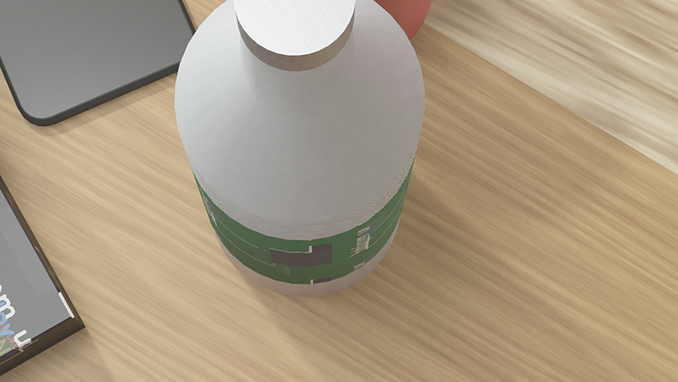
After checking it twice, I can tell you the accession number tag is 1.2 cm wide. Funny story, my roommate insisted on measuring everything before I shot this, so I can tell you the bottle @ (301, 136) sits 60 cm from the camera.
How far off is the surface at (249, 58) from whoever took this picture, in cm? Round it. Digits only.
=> 56
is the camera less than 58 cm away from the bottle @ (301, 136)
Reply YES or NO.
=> NO
